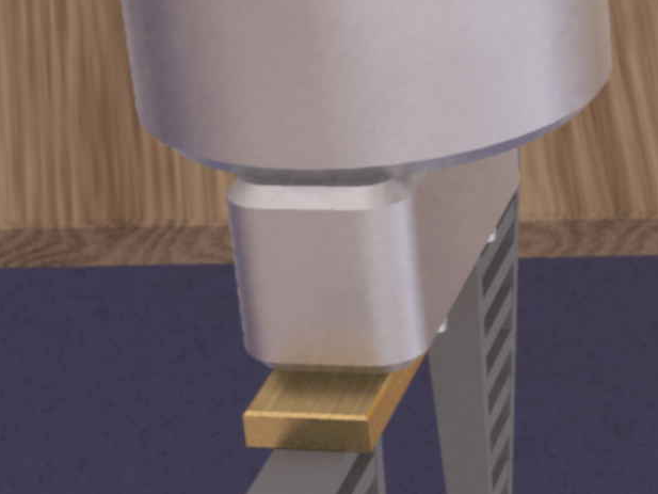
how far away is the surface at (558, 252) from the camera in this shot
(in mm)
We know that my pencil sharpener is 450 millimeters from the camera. Maybe 810 millimeters.
